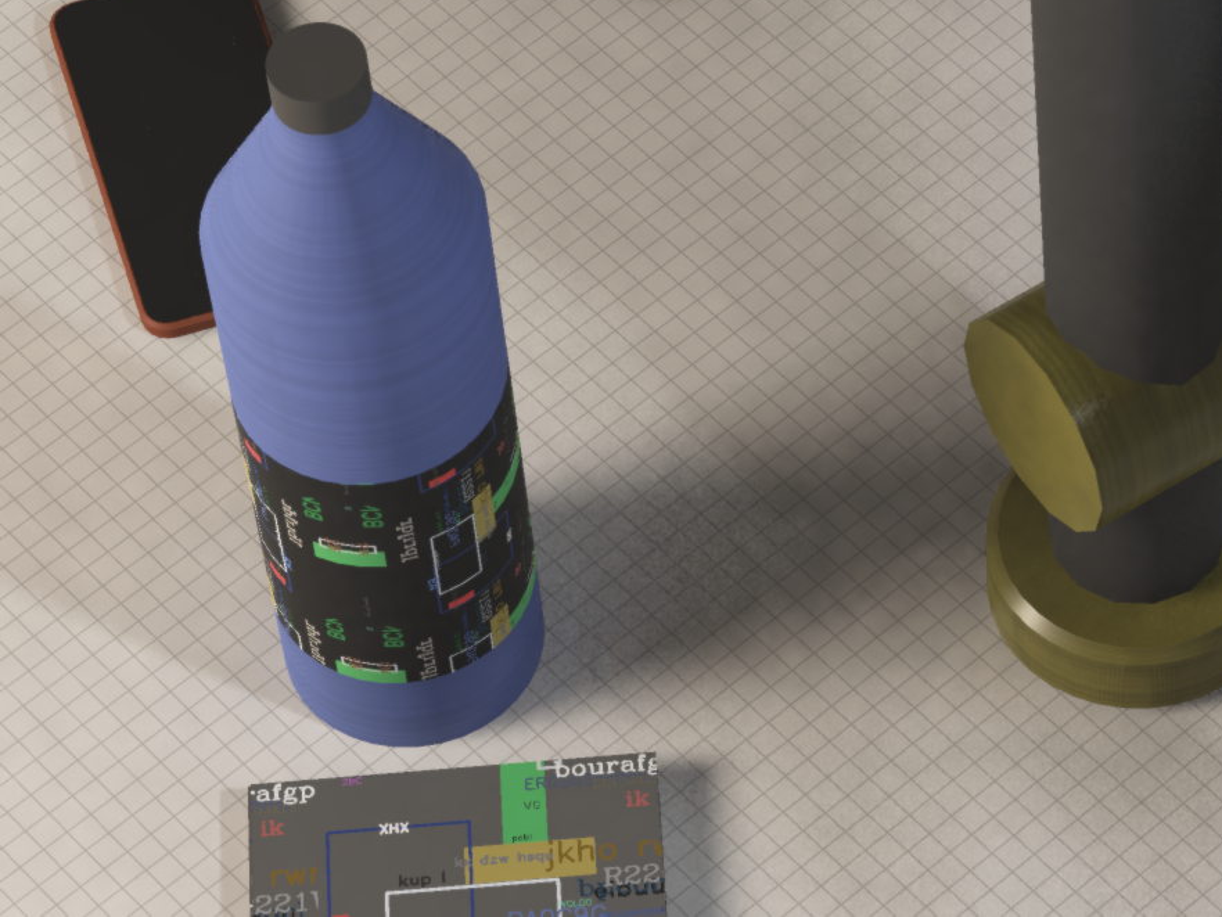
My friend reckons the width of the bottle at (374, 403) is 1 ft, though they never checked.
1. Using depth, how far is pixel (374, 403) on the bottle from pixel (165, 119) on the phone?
1.1 ft
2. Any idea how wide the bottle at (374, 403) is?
0.3 ft
